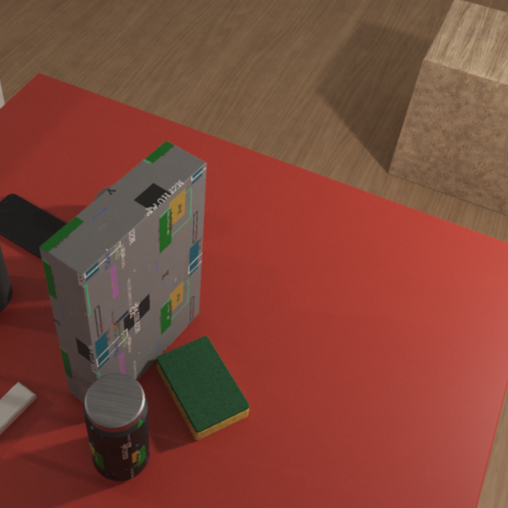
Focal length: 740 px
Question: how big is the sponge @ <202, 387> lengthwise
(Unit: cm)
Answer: ~11.6 cm.

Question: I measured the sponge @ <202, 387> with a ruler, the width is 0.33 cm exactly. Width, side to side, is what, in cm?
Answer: It looks closer to 7.7 cm, so I'd double-check that 0.33 cm.

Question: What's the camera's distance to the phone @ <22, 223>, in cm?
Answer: ~110.8 cm.

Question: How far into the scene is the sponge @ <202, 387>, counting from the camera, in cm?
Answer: ~91.5 cm.

